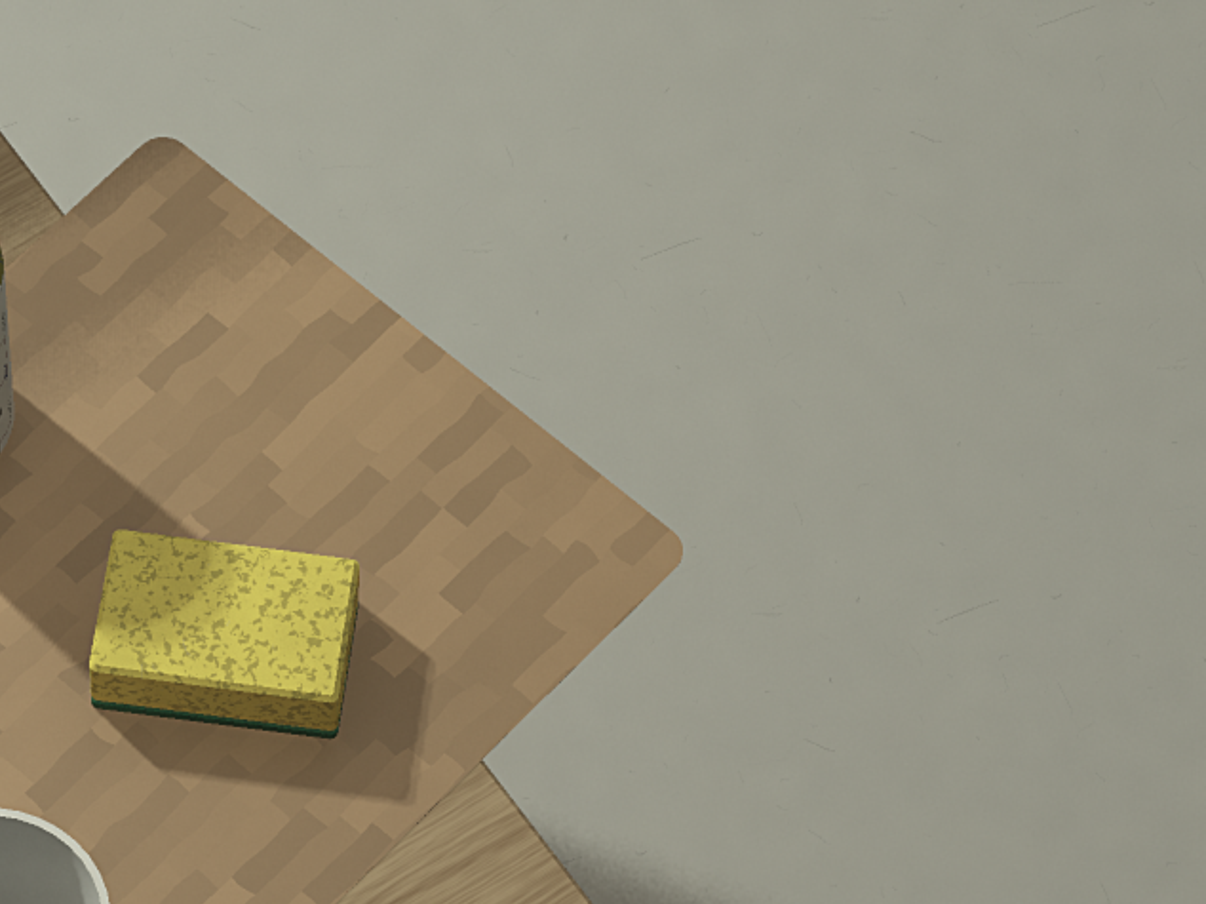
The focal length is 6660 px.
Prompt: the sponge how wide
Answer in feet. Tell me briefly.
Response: Somewhere near 0.2 feet.

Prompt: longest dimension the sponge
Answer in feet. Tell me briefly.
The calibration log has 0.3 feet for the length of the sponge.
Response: 0.3 feet.

